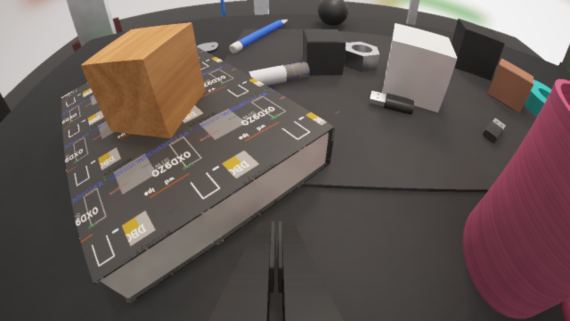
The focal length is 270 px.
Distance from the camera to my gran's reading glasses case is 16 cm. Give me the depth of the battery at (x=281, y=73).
21 cm
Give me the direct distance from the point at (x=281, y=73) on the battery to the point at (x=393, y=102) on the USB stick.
9.1 cm
